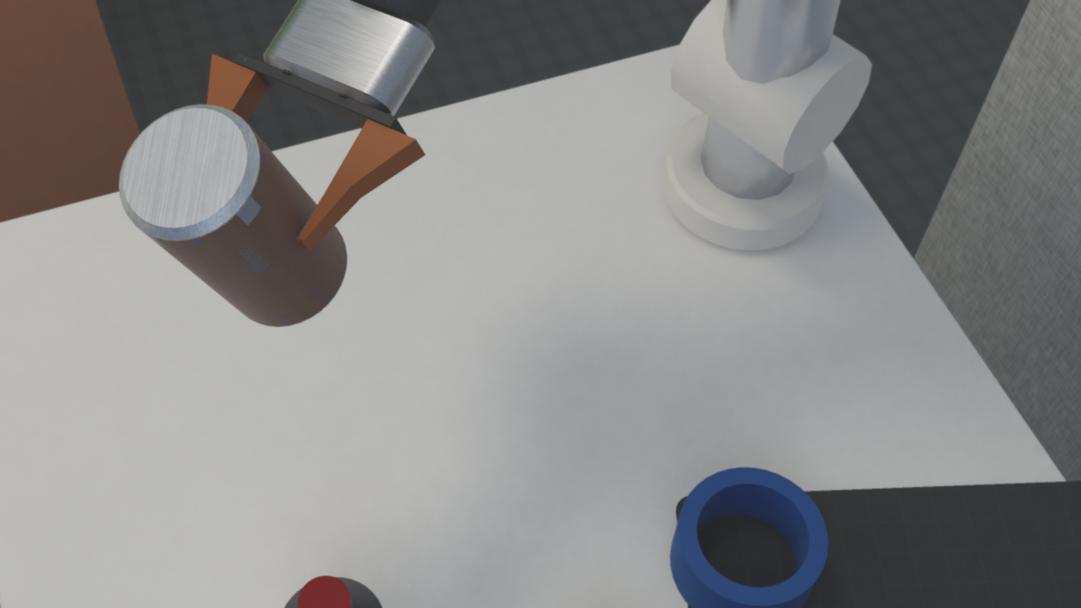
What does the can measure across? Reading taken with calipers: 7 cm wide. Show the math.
Actual size = 7.0 cm (given)
So the width is 7.0 cm.
